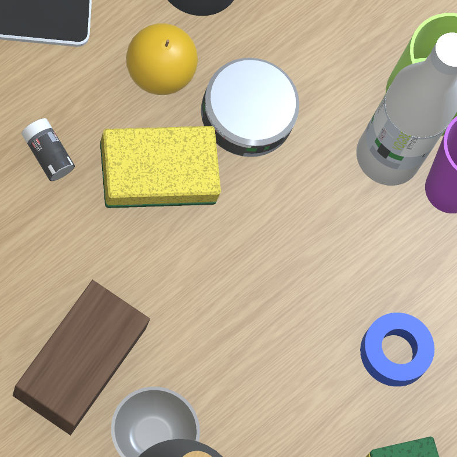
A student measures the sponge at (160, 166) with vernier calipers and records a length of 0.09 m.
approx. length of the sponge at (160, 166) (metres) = 0.09
